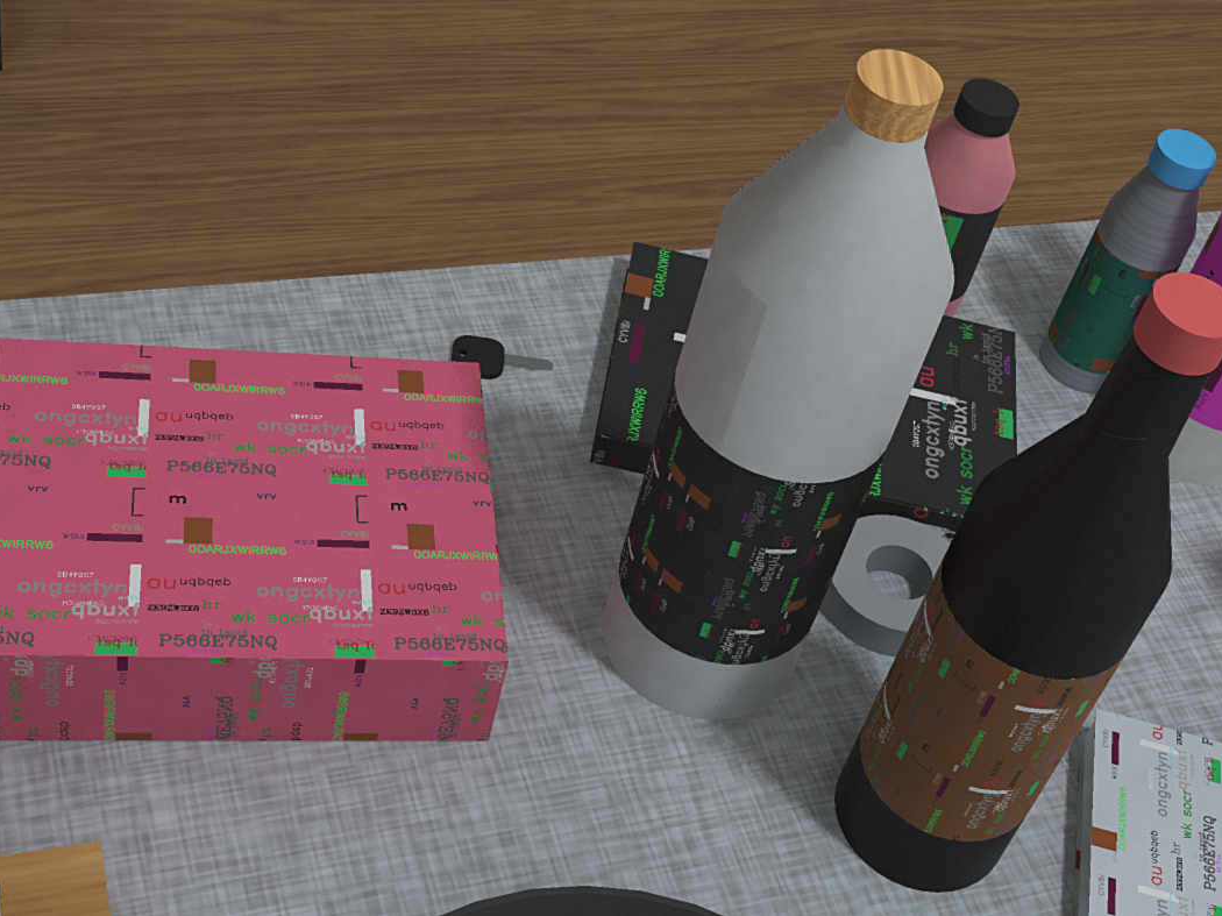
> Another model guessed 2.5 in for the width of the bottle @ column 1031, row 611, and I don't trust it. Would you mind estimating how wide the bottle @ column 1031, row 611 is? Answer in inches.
2.9 in
